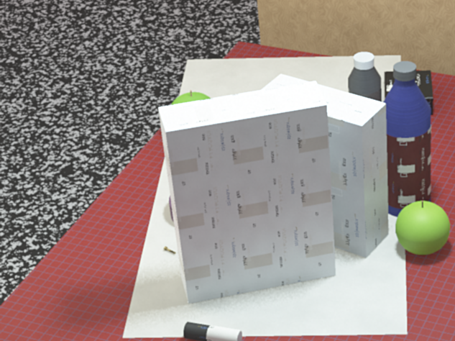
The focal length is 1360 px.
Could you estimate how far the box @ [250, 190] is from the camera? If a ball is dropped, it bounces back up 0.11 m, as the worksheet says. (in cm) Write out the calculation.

Physical size ≈ 19.8 cm
Edges: (171, 203), (330, 181)
Size in pixels = sqrt((330 - 171)^2 + (203 - 181)^2) = 161 px
Distance = focal length * physical size / size in pixels = 1360 * 19.8 / 161 = 167.3 cm
